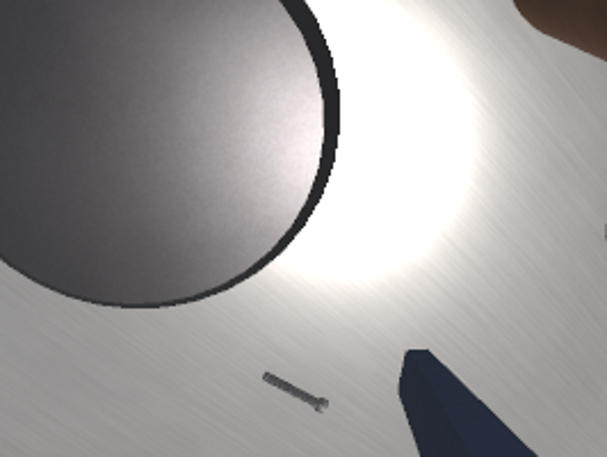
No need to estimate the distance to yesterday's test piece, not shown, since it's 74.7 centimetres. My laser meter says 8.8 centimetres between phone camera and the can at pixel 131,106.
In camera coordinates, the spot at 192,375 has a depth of 14.4 centimetres.
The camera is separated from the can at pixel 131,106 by 8.8 centimetres.
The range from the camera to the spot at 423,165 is 12.7 centimetres.
